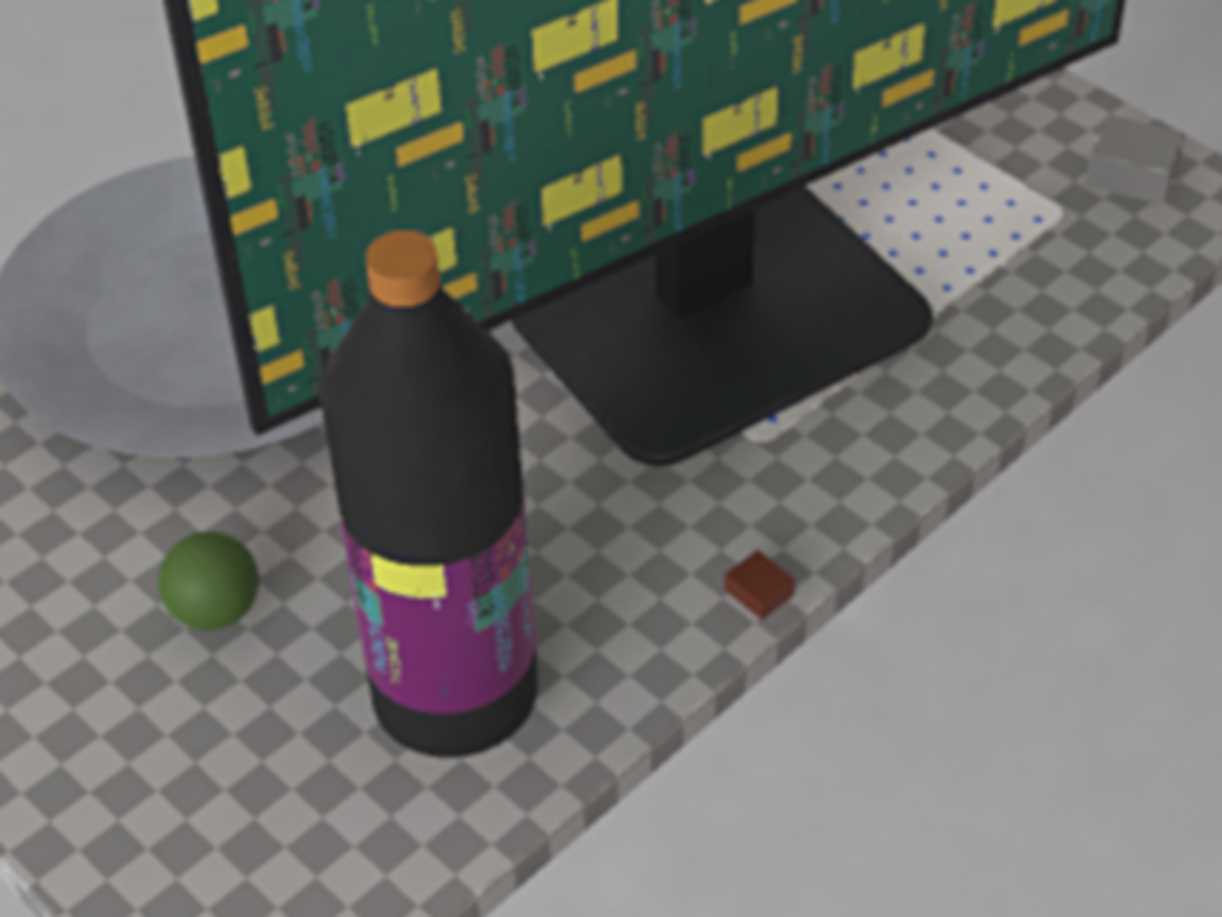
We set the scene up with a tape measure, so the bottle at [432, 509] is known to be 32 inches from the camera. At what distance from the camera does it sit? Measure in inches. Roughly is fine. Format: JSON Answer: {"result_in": 32}
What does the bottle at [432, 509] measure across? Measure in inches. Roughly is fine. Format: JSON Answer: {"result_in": 3}
